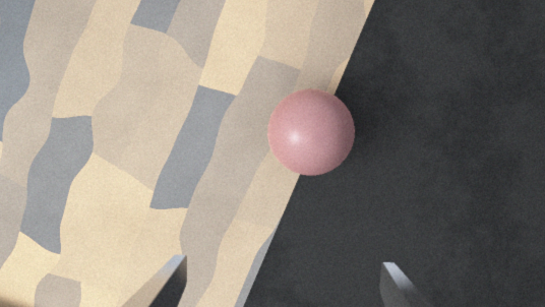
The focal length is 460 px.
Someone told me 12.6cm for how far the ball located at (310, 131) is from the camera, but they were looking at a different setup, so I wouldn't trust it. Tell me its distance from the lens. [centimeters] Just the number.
19.2
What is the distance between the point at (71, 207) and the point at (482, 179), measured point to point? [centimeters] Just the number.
21.4
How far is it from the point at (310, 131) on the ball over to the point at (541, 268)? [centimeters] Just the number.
15.4
